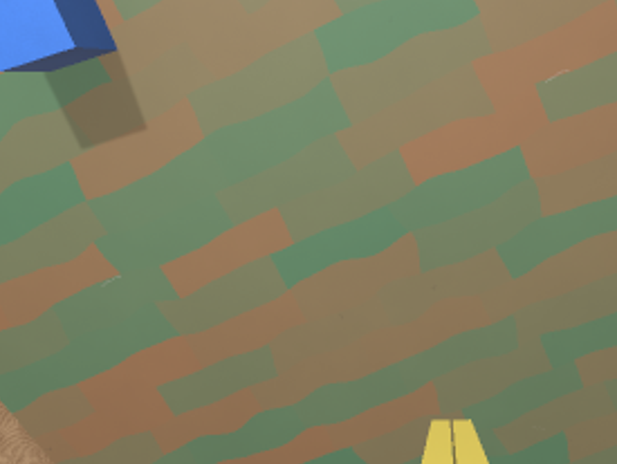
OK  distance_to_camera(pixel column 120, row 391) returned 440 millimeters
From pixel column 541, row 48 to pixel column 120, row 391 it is 365 millimeters.
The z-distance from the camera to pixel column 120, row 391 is 440 millimeters.
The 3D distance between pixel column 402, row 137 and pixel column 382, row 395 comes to 182 millimeters.
